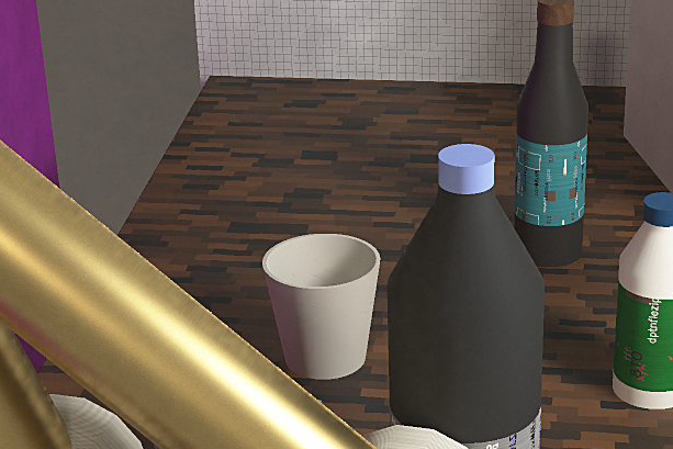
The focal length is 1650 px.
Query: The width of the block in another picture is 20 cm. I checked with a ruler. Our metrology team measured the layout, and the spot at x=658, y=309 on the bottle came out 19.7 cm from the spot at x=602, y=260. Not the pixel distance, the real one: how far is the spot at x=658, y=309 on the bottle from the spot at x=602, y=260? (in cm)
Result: 19.7 centimeters
